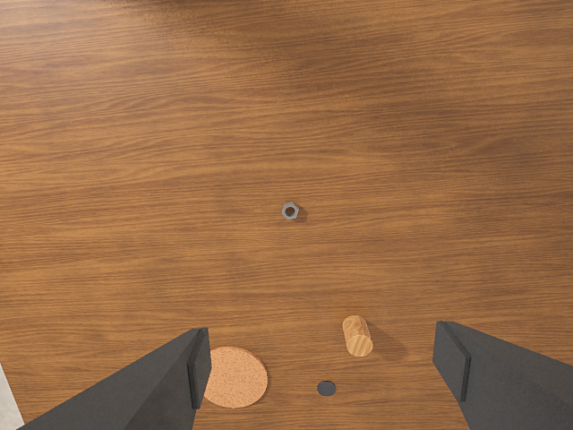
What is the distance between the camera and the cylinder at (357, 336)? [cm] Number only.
35.8

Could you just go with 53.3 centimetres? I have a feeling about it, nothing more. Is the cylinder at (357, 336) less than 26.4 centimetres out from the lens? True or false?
False.

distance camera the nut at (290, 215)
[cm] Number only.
35.6

